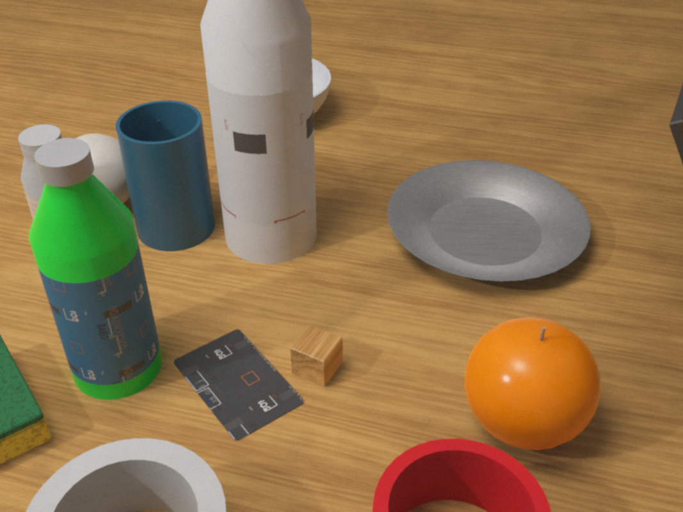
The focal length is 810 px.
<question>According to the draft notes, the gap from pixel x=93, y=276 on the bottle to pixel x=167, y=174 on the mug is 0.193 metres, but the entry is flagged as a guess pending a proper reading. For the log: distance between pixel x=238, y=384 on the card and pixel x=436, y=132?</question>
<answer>0.367 metres</answer>
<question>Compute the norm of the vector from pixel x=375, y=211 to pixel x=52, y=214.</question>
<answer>0.311 metres</answer>
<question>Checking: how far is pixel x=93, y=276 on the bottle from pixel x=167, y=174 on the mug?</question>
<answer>0.159 metres</answer>
